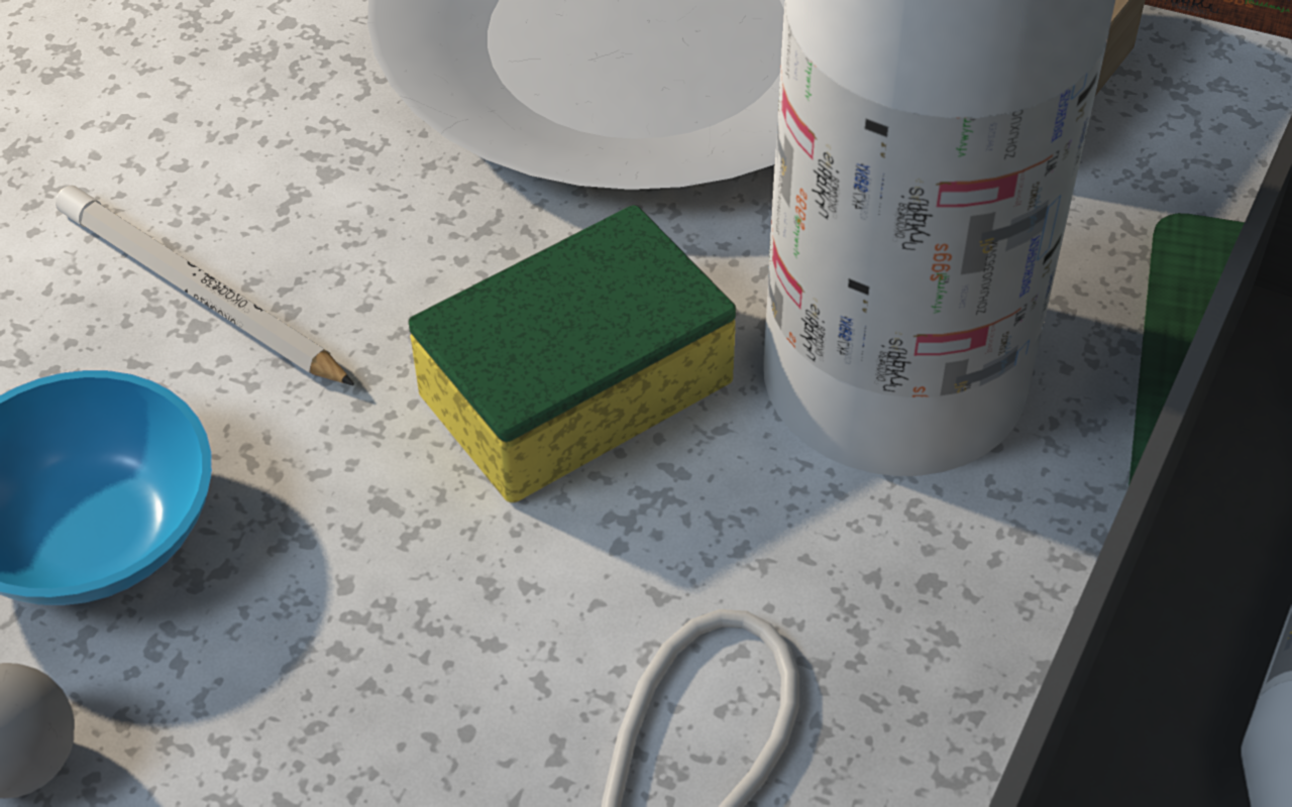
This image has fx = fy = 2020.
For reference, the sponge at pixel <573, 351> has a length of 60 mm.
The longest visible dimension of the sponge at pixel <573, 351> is 60 mm.
